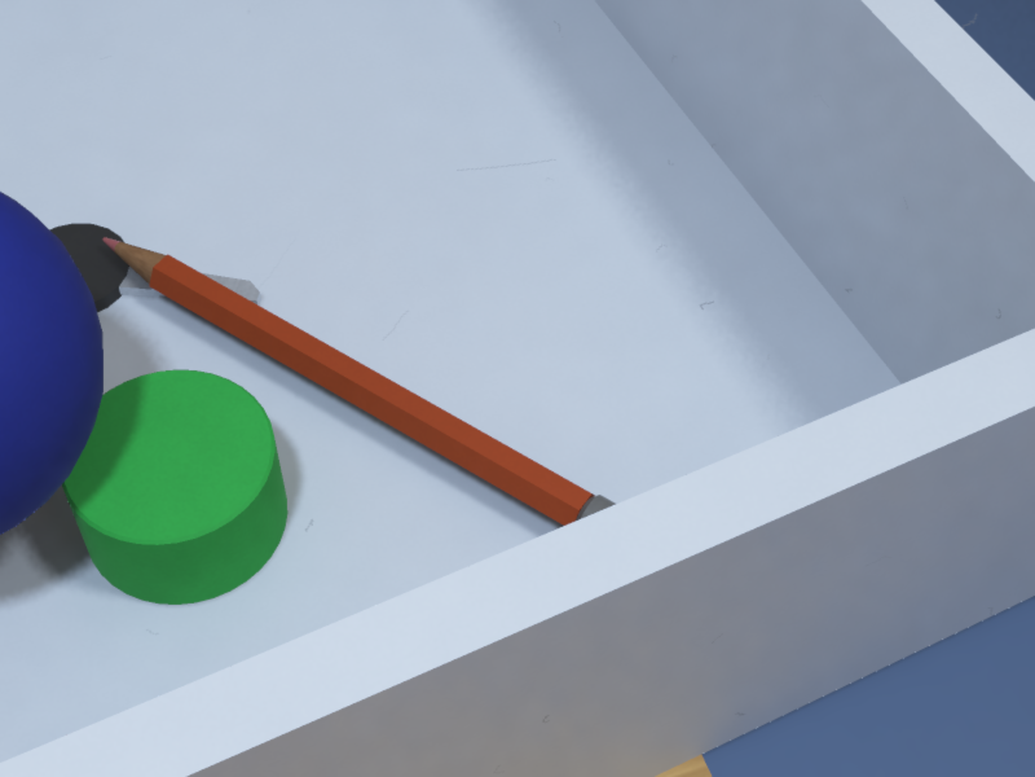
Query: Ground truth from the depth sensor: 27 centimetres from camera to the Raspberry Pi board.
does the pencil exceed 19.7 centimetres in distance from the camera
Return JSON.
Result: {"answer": true}
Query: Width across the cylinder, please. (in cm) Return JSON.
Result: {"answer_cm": 3.8}
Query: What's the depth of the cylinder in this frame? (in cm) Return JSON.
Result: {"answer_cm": 28.7}
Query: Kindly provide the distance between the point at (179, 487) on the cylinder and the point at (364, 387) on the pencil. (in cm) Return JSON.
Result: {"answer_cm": 4.5}
